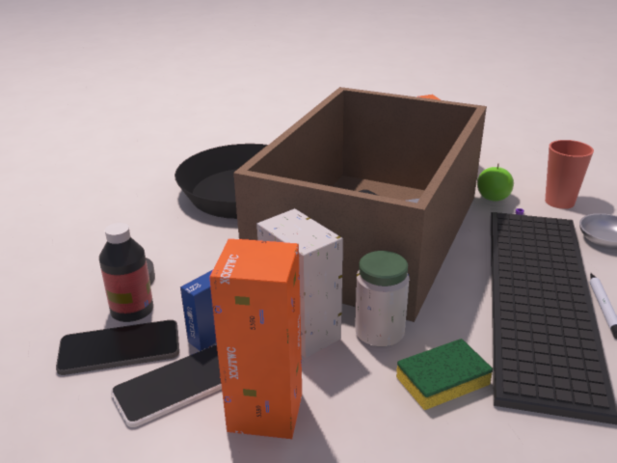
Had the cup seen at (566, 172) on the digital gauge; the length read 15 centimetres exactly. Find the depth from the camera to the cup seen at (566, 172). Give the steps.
True size ≈ 15.0 cm (as stated)
Opposite edges: (566, 209), (571, 140)
Size in pixels = √((571 - 566)² + (209 - 140)²) = 69 px
Focal length ≈ 650 px
Distance from the camera = focal length · true size / size in pixels = 650 · 15.0 / 69 = 141.3 cm
